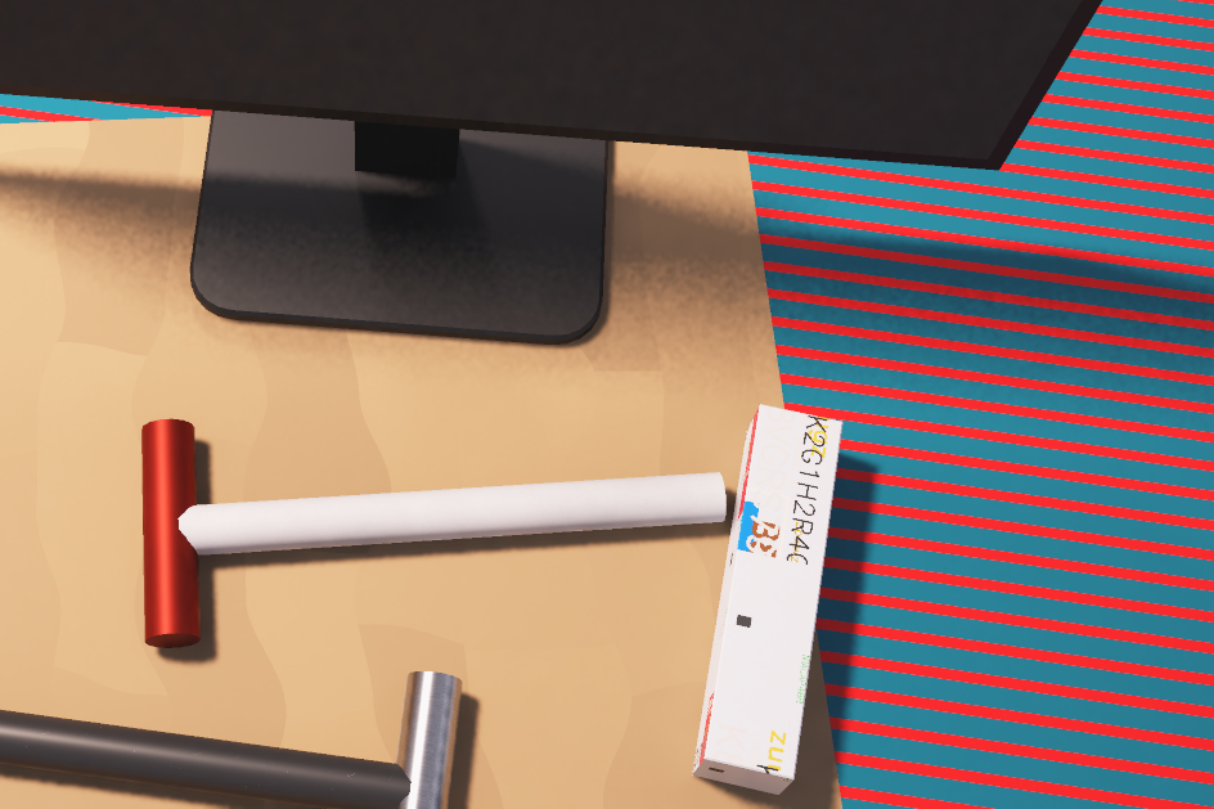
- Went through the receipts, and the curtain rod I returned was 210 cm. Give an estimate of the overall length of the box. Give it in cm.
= 18.4
